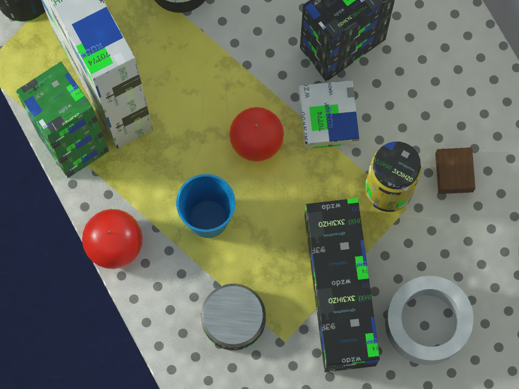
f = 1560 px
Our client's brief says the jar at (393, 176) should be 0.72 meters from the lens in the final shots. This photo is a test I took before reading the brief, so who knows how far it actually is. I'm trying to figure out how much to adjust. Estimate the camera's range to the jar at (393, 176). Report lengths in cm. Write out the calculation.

Real size ≈ 6.2 cm
Edge pixels: (369, 170), (417, 183)
Size in the image = sqrt((417 - 369)^2 + (183 - 170)^2) = 50 px
Distance from the camera = focal length * real size / size in the image = 1560 * 6.2 / 50 = 193.4 cm
